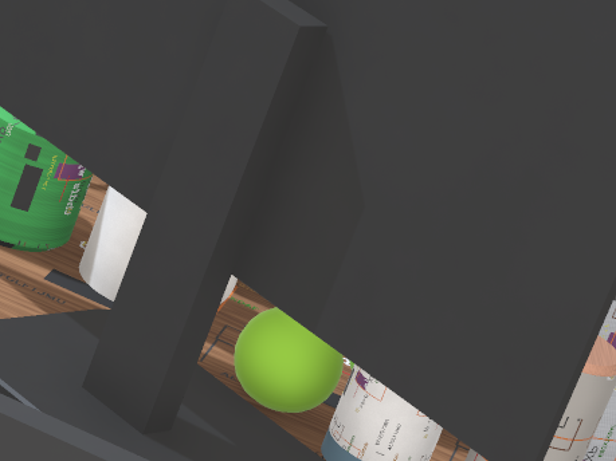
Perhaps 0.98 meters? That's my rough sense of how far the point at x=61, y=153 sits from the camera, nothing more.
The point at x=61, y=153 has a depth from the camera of 2.05 meters.
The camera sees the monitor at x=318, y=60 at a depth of 1.81 meters.
